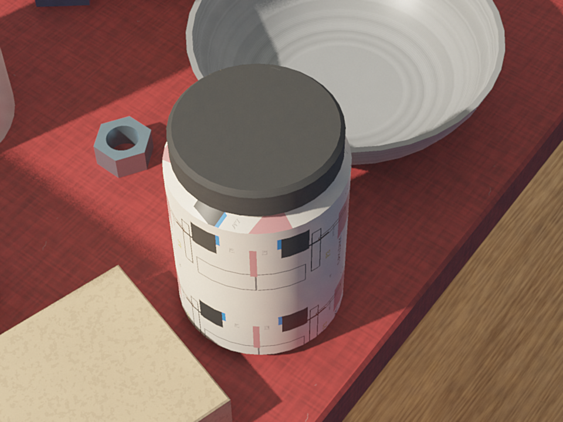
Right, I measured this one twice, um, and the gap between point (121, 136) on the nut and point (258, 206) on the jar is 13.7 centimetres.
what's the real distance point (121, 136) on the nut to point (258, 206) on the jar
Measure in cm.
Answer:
13.7 centimetres.
